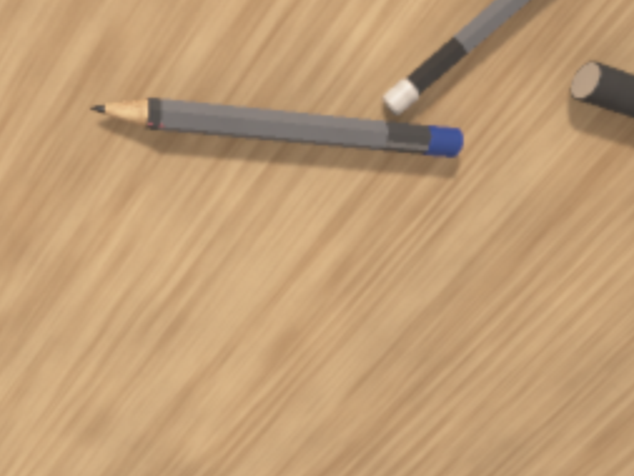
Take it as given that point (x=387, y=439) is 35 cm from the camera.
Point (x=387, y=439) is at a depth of 35 cm.
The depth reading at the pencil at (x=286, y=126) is 26 cm.
